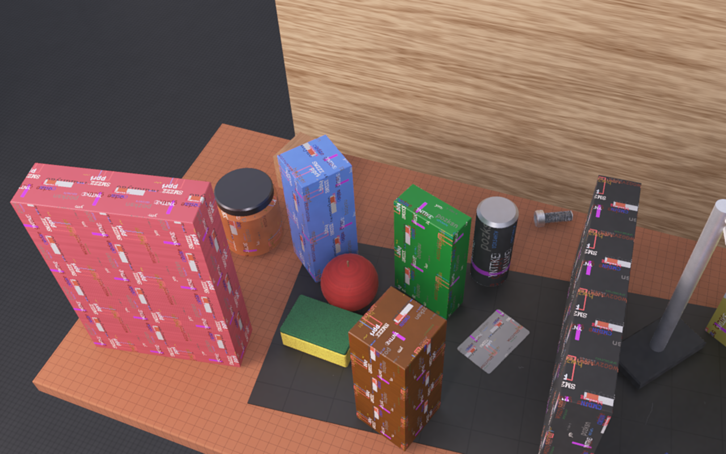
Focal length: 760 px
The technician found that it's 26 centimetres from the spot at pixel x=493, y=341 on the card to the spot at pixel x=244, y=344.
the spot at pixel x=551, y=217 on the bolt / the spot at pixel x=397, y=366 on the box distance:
36 centimetres.
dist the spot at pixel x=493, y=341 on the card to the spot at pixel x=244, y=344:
26 centimetres.
